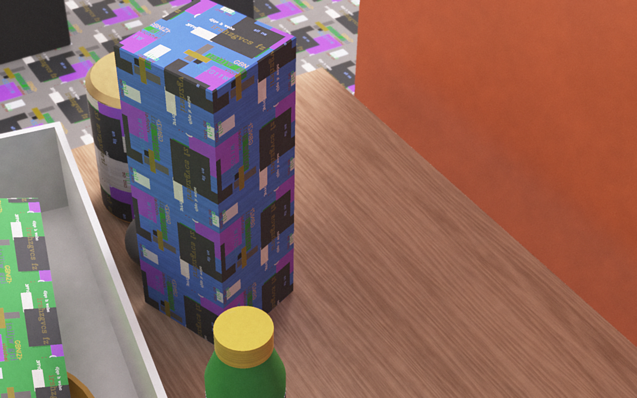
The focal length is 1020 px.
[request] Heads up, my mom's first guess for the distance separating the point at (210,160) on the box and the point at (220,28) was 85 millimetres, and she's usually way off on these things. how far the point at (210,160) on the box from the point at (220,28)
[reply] Somewhere around 76 millimetres.
